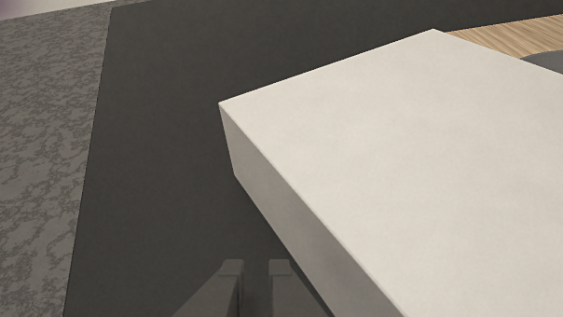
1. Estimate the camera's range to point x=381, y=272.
13.3 cm.
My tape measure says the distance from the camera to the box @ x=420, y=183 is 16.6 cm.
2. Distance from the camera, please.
16.6 cm.
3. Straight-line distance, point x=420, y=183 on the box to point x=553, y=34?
38.6 cm.
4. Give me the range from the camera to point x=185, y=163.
29.7 cm.
